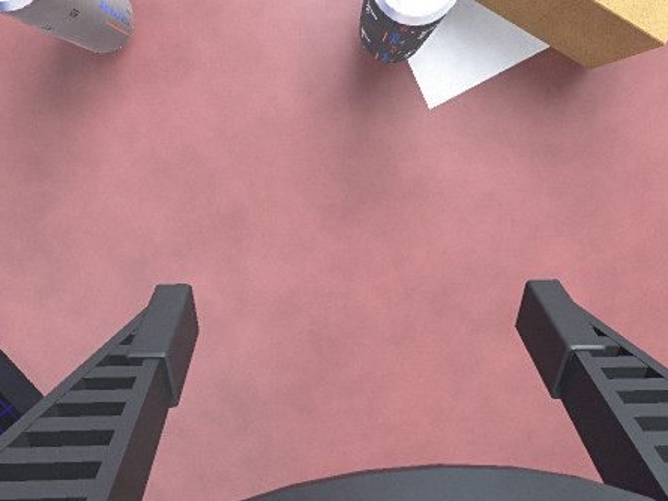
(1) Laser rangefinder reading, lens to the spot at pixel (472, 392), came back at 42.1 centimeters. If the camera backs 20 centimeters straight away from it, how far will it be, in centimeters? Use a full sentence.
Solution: It works out to 62.1 centimeters.
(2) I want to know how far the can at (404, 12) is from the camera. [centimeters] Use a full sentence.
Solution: Seen from the camera, the can at (404, 12) lies at a depth of 25.7 centimeters.
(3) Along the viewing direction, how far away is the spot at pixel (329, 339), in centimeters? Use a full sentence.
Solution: The camera is separated from the spot at pixel (329, 339) by 41.3 centimeters.
